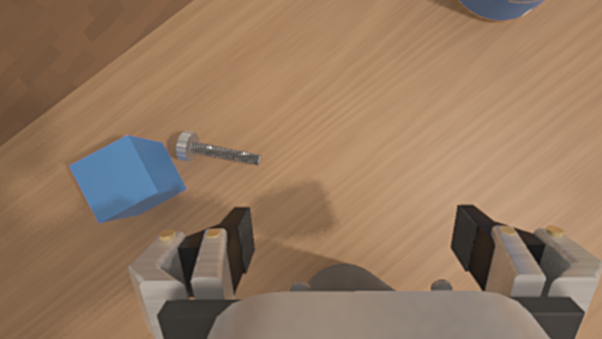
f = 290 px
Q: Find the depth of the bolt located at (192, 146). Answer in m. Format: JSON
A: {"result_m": 0.193}
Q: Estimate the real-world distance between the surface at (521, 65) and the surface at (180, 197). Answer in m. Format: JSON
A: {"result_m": 0.251}
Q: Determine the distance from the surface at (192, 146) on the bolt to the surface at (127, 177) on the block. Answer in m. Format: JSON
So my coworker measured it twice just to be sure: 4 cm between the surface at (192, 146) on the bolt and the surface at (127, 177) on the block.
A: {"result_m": 0.04}
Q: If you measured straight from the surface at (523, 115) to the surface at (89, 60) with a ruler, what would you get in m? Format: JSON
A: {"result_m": 0.307}
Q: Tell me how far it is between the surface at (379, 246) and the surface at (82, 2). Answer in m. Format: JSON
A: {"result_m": 0.269}
